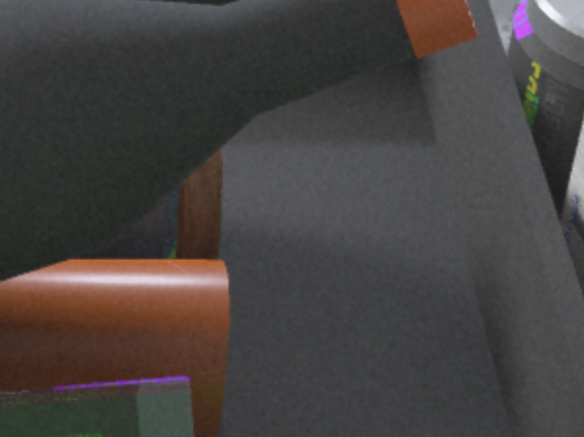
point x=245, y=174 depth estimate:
730 millimetres
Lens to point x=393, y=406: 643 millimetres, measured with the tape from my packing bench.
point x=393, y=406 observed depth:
643 millimetres
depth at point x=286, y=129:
754 millimetres
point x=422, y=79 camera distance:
783 millimetres
